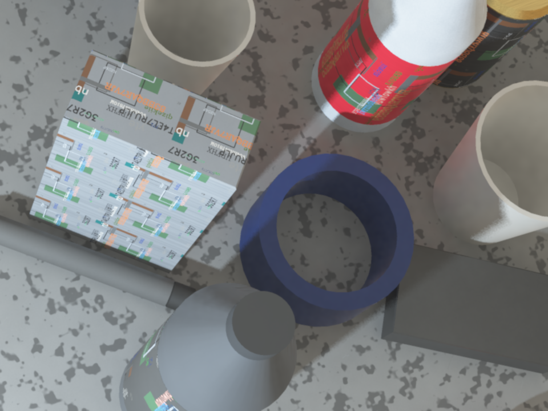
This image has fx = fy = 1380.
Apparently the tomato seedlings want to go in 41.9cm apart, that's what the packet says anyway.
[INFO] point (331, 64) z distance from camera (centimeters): 86.8
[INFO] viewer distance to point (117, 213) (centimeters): 77.5
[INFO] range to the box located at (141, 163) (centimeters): 69.3
